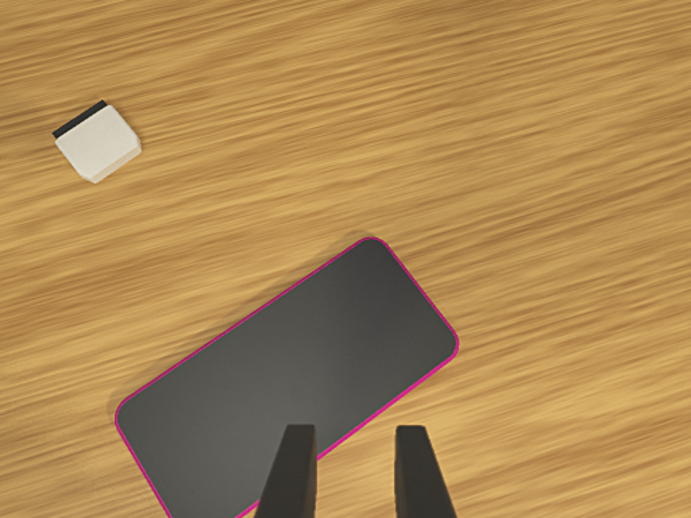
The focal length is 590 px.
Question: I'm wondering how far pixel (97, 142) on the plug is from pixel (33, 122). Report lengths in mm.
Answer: 46 millimetres.

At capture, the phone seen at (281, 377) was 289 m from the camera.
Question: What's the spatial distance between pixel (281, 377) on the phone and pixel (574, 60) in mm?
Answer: 254 millimetres.

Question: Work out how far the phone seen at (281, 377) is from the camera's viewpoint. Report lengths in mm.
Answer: That 289 m doesn't fit this picture. I'd estimate 289 millimetres.

